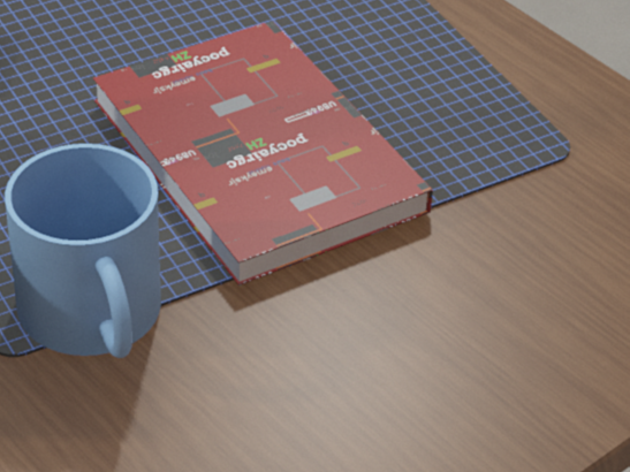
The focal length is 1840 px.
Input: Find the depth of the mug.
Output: 0.985 m
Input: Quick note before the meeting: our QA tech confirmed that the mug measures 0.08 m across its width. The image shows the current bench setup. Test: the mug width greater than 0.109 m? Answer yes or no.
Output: no
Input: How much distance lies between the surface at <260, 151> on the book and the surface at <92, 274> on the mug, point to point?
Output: 0.184 m
